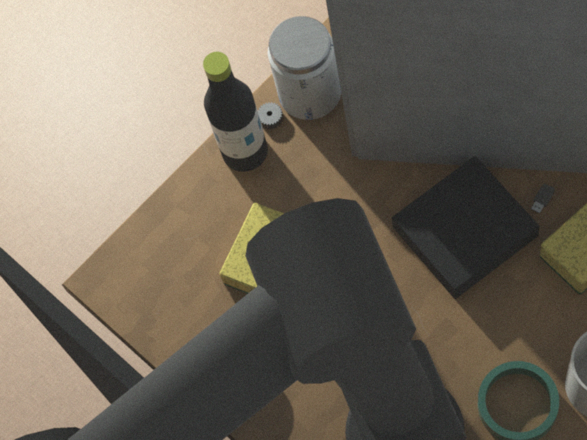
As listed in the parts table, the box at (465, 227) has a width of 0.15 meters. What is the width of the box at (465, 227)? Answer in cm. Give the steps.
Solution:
Actual size = 15.0 cm (given)
No estimate is needed, so the answer is 15.0 cm.
